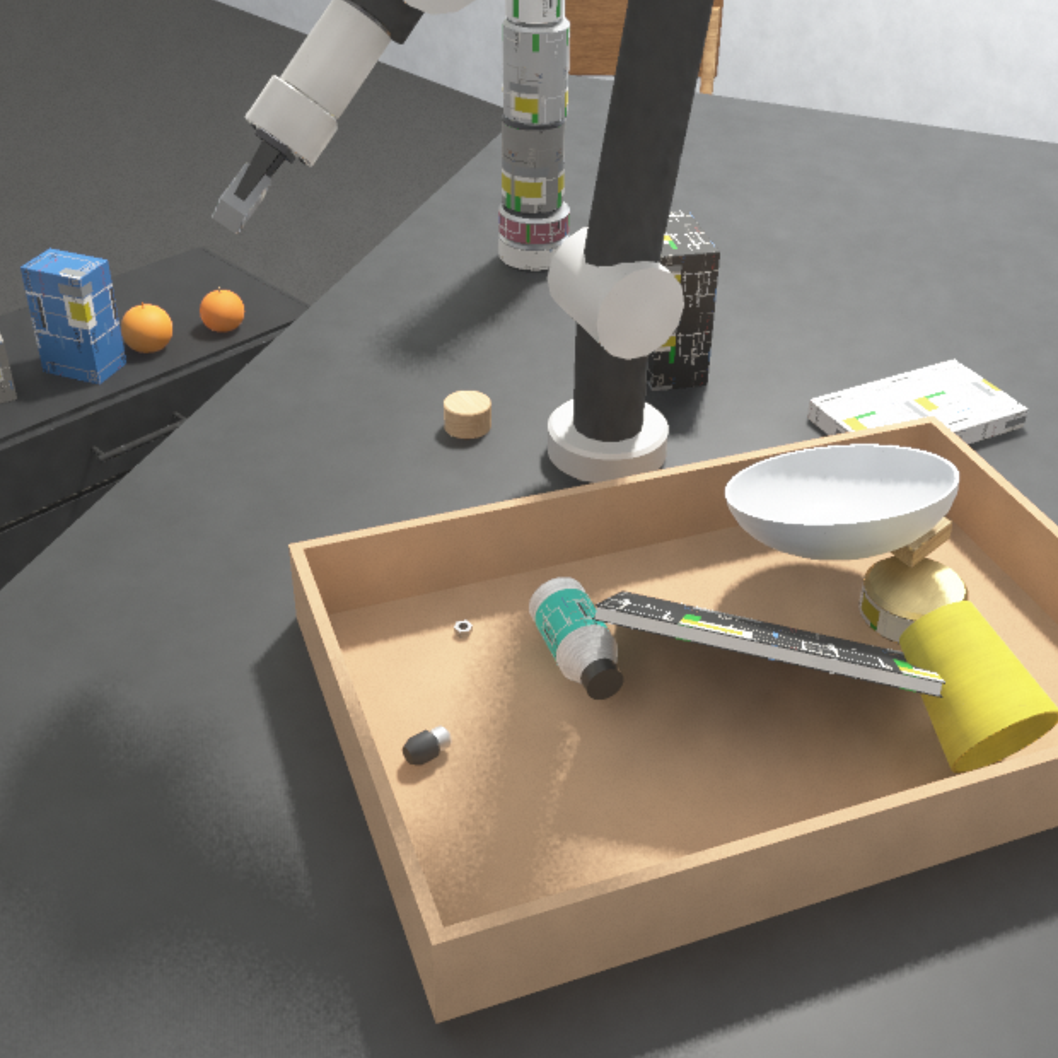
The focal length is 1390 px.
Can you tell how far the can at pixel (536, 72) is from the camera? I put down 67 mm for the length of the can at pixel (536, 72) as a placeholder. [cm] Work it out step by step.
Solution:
Physical size ≈ 10.5 cm
Edges: (536, 28), (536, 125)
Size in pixels = 125 - 28 = 97 px
Distance = focal length * physical size / size in pixels = 1390 * 10.5 / 97 = 150.5 cm
